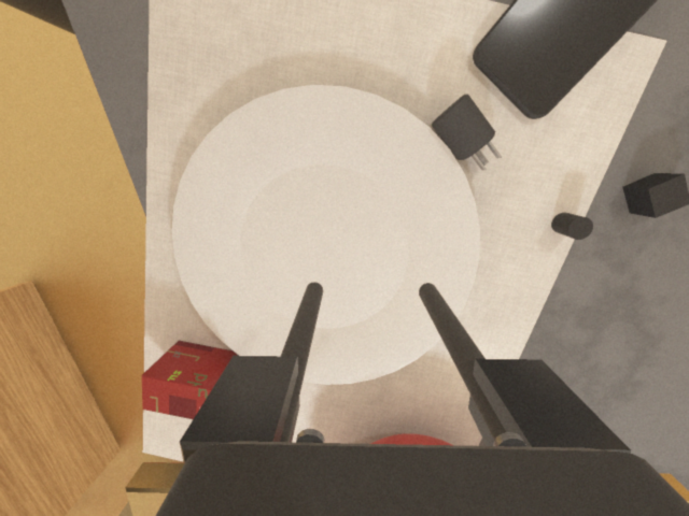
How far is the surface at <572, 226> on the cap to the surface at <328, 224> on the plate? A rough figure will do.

19 cm

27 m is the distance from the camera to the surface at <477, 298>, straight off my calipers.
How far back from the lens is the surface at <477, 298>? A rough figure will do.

27 m can't be right. It looks like about 27 cm.

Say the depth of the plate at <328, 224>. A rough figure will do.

26 cm

